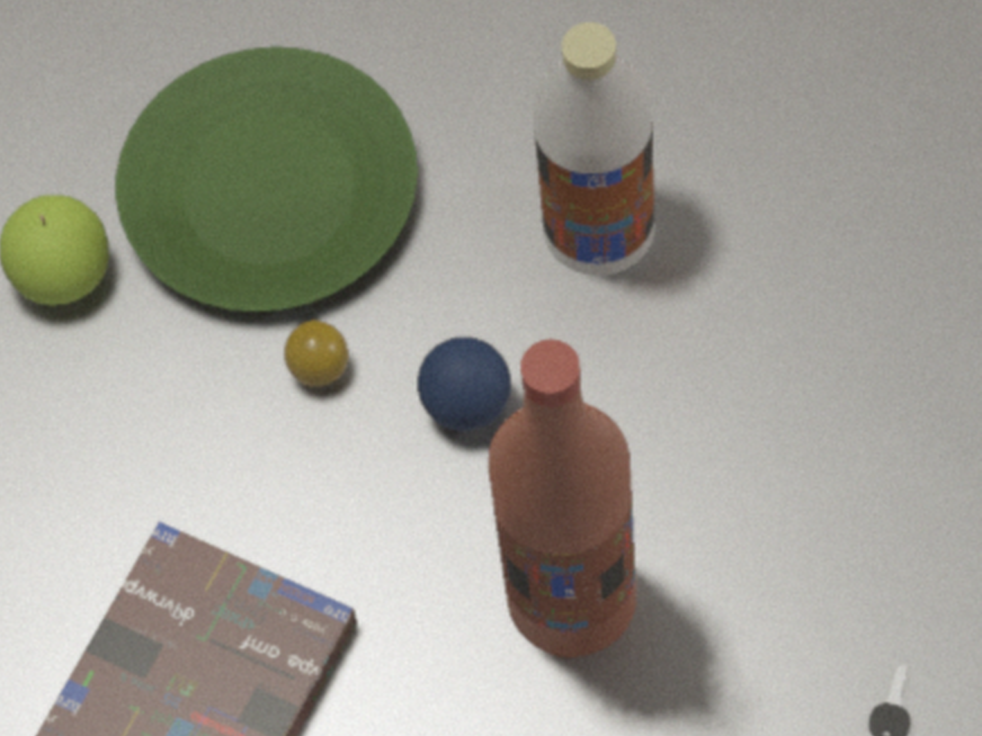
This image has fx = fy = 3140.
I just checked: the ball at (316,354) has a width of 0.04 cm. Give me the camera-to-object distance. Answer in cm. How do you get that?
0.04 cm can't be right, so I'll go by the picture.
True span ≈ 3.8 cm
Opposite edges: (284, 354), (347, 354)
Span in pixels = 347 − 284 = 63 px
Depth = focal length × true span / span in pixels = 3140 × 3.8 / 63 = 189.4 cm
